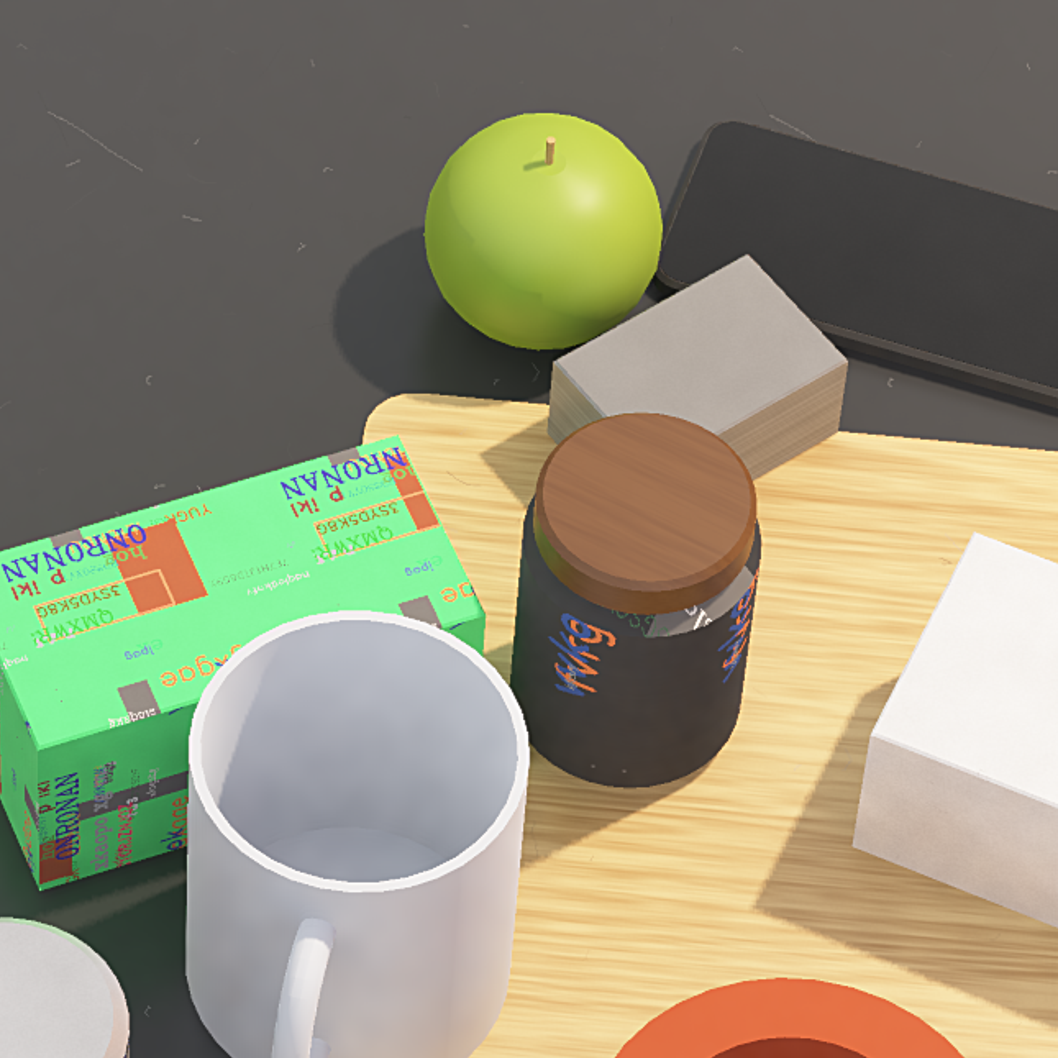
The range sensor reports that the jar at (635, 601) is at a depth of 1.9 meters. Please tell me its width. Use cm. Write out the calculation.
Depth ≈ 190.0 cm (your figure)
Opposite edges: (519, 589), (752, 611)
Size in the image = √((752 - 519)² + (611 - 589)²) = 234 px
Focal length ≈ 6670 px
Real size = depth × size in the image / focal length = 190.0 × 234 / 6670 = 6.7 cm
